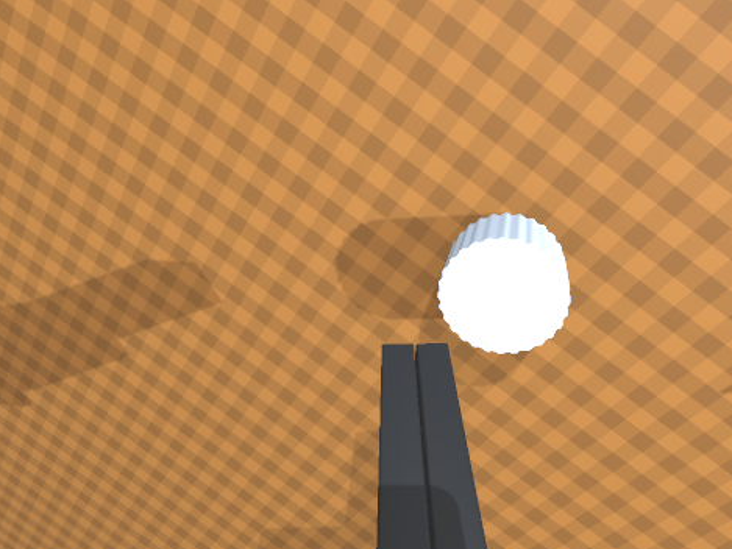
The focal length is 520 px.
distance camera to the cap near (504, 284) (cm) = 16
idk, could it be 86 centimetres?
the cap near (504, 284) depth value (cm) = 16
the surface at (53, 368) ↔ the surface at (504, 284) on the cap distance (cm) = 24
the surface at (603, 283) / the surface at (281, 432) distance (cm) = 16
